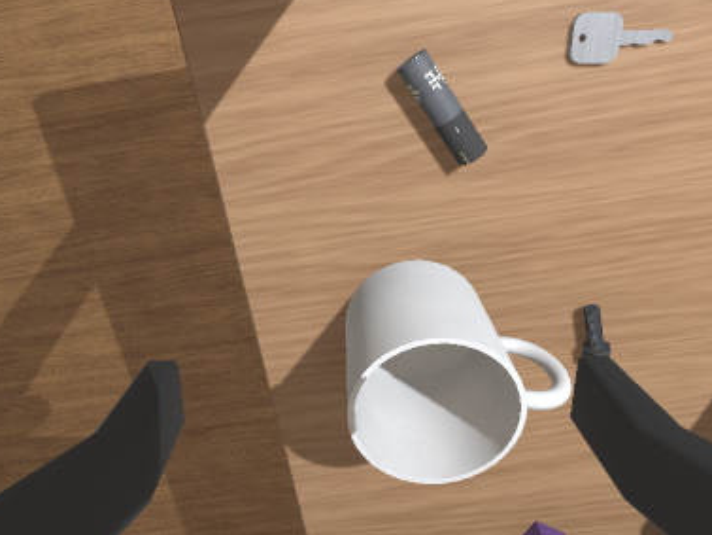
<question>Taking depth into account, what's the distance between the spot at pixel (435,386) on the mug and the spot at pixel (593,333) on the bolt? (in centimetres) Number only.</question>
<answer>10.7</answer>
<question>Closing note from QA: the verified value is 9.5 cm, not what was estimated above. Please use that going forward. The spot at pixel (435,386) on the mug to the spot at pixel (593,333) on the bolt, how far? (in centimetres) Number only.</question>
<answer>9.5</answer>
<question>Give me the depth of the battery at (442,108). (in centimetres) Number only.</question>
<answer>25.4</answer>
